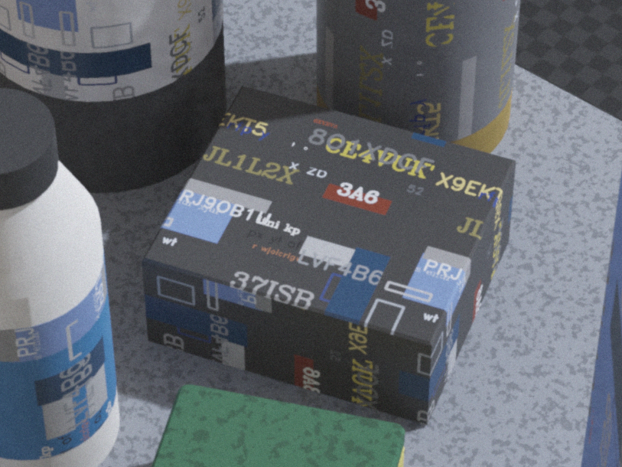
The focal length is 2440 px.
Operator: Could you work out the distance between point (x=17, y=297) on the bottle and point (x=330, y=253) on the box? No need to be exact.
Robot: 0.11 m
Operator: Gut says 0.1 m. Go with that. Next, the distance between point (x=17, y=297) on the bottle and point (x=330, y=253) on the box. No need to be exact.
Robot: 0.11 m
